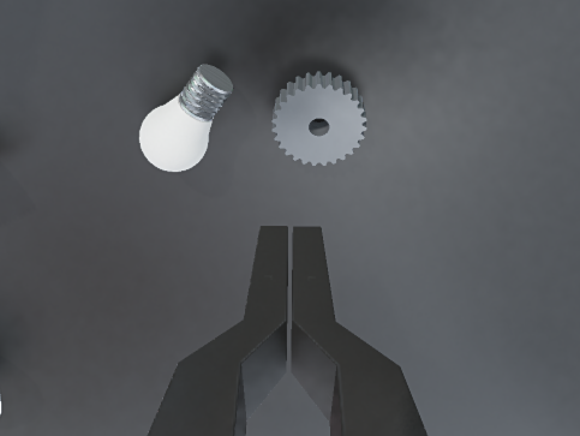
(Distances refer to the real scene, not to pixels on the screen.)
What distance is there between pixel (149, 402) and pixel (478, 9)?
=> 24.2 cm.
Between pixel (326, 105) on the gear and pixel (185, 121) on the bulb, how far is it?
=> 4.1 cm.
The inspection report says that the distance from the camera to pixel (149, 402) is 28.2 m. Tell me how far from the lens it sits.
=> Roughly 28.2 cm. The 28.2 m figure must have the wrong number or unit.
